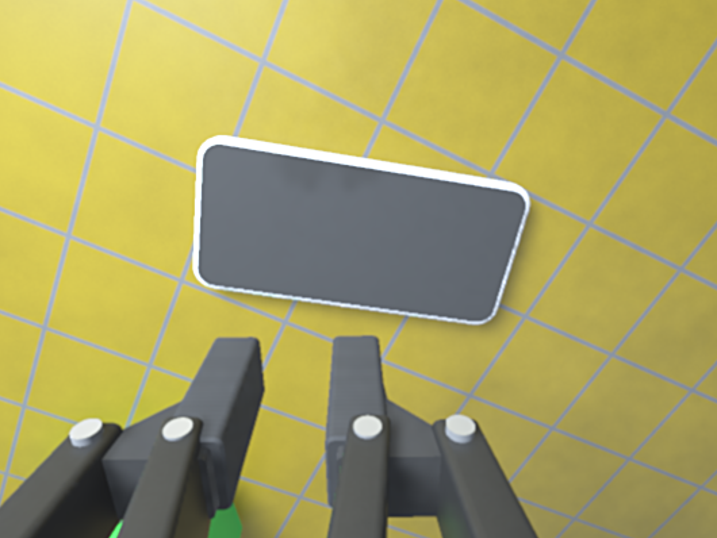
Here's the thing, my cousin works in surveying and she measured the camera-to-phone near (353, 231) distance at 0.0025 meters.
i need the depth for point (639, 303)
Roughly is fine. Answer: That's 0.23 meters.
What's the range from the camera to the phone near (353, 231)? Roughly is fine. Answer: Roughly 0.2 meters. The 0.0025 meters figure must have the wrong number or unit.
